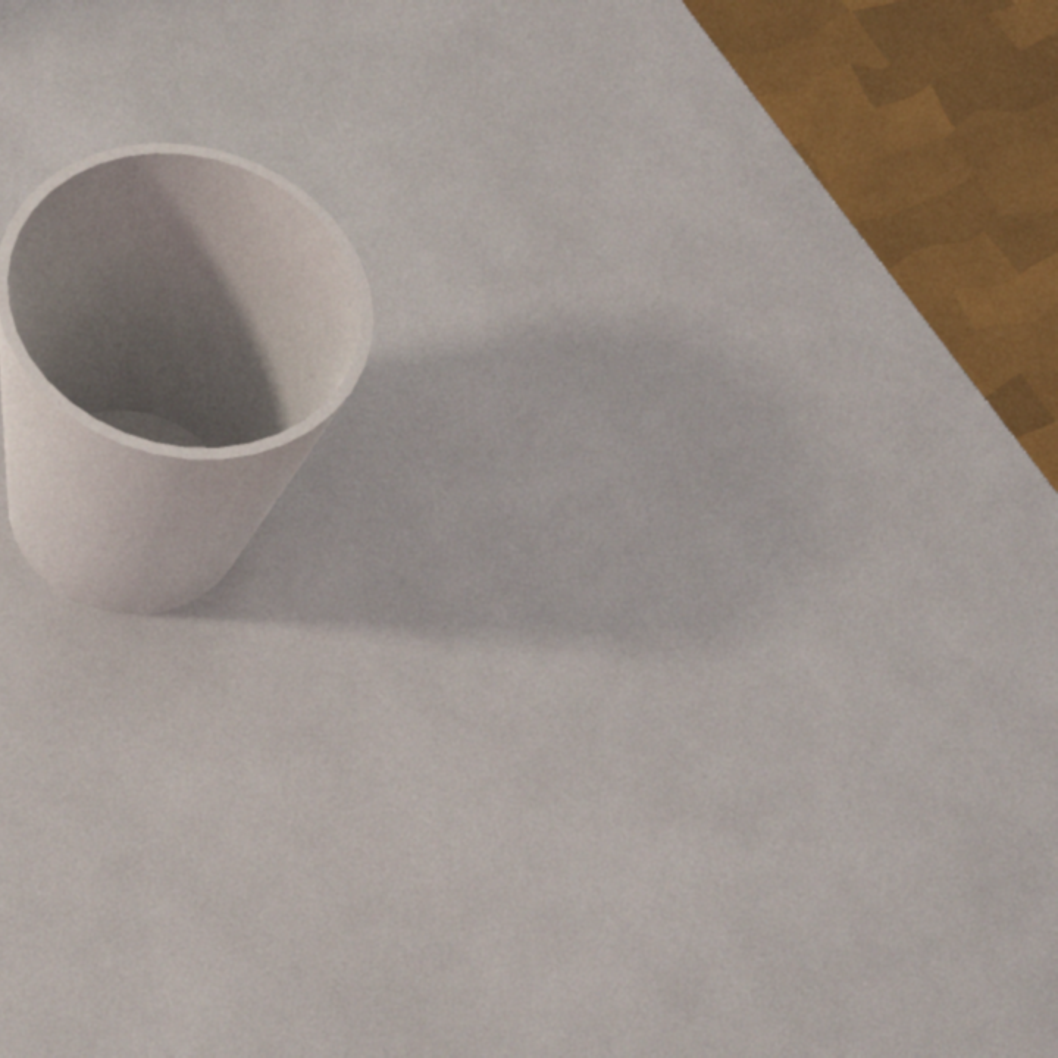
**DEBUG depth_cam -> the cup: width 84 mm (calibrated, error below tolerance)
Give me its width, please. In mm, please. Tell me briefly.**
84 mm wide.

